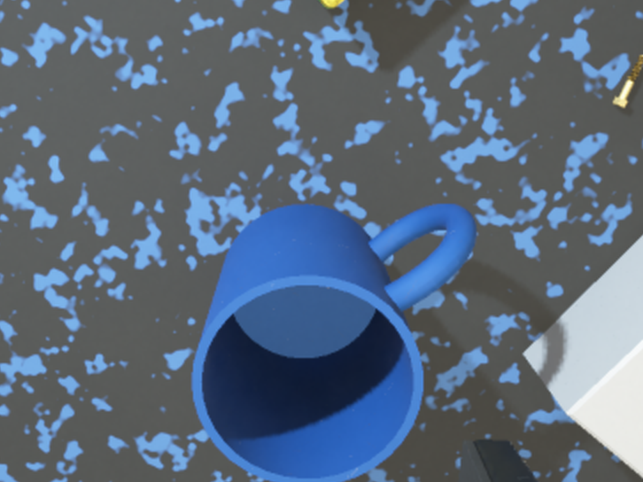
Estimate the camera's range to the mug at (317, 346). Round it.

around 33cm

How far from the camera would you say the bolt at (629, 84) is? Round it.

around 31cm

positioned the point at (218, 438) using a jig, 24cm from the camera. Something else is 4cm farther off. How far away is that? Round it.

28cm

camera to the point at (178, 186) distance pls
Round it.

around 32cm

